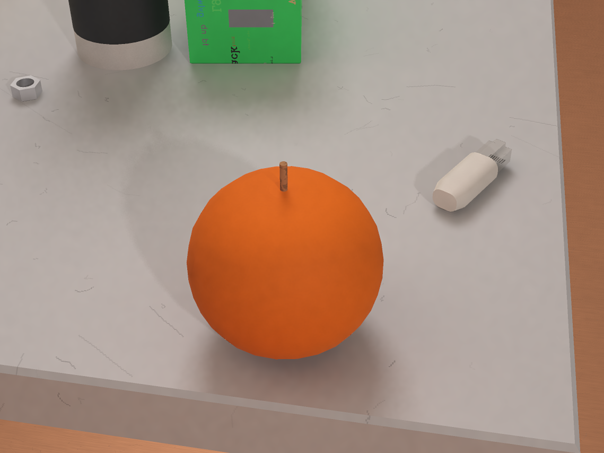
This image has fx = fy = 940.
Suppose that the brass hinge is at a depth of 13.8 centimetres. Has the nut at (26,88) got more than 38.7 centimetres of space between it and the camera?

Yep.

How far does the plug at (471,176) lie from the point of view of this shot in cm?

39.6 centimetres.

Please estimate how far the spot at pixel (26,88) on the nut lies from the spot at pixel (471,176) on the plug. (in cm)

22.4 centimetres.

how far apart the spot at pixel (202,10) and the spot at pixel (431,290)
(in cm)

20.6 centimetres.

